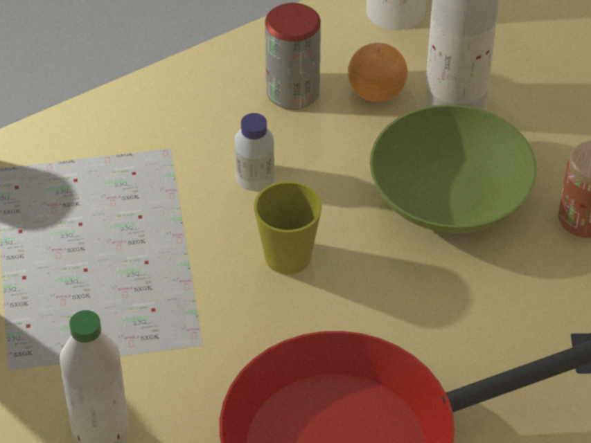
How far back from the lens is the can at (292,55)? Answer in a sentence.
I'd say 6.8ft.
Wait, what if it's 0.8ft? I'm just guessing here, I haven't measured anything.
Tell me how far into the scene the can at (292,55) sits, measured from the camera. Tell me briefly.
Roughly 6.8ft.
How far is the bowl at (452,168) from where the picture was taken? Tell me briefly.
Close to 6.8ft.
